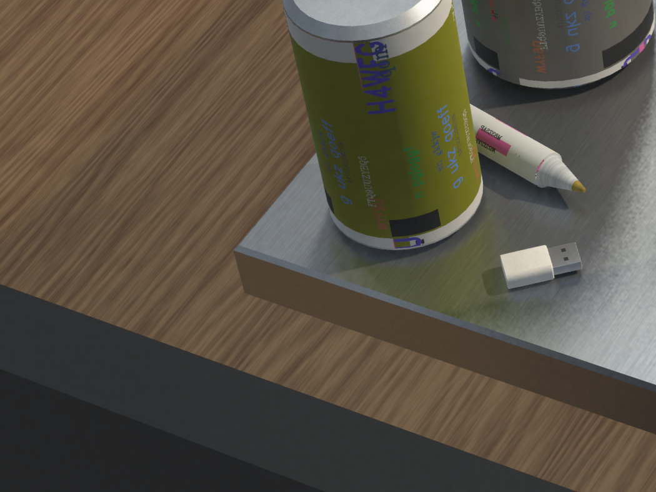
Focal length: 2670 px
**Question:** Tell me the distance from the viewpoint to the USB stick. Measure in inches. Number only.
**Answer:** 42.6

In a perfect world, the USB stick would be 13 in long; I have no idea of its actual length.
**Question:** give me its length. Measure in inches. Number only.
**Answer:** 1.3

